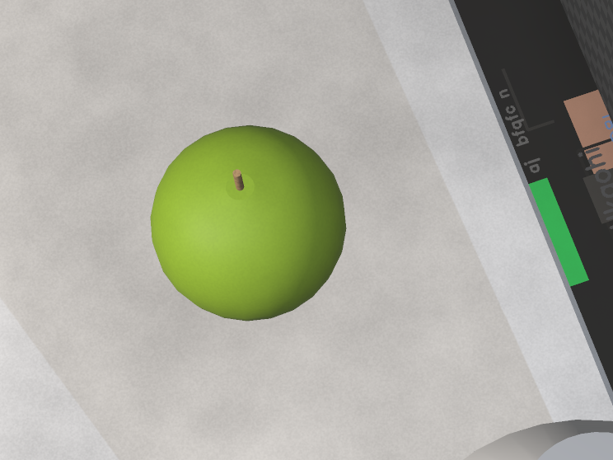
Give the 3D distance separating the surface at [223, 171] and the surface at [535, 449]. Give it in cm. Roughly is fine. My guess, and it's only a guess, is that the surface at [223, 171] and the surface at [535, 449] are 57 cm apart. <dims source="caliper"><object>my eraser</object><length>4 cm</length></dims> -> 27
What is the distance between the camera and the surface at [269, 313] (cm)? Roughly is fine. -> 82
